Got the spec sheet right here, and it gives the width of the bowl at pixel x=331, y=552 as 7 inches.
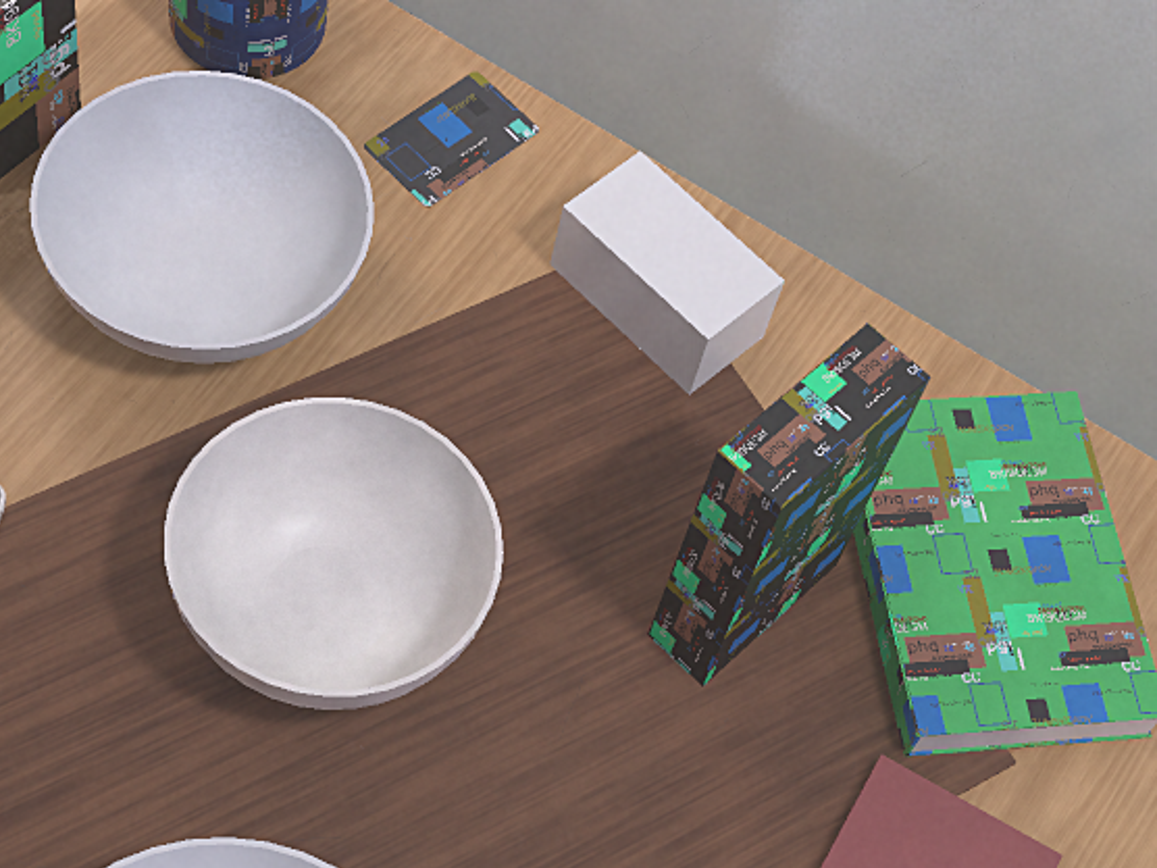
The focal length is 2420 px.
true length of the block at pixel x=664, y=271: 5 inches
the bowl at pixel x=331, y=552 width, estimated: 7 inches
